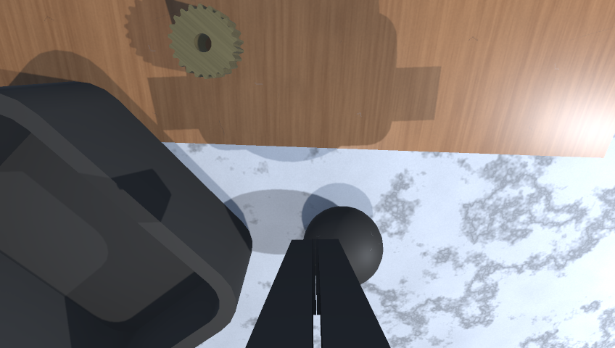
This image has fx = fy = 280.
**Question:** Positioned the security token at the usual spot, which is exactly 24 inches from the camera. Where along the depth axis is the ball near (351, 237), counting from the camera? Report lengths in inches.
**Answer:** Approx. 4.7 inches

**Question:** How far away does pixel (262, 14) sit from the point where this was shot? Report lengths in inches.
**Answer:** Approx. 4.7 inches

